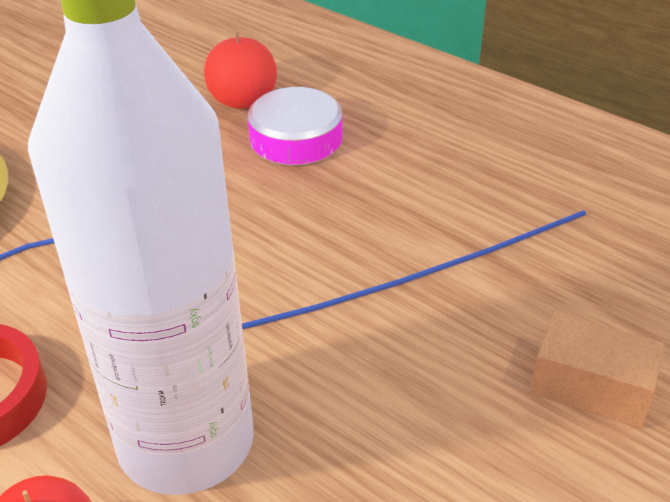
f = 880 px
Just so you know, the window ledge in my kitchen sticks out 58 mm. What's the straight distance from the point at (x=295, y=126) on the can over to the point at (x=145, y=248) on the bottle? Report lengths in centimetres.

It comes to 38.6cm.

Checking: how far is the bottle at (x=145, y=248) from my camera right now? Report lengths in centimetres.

It's 40.6cm away.

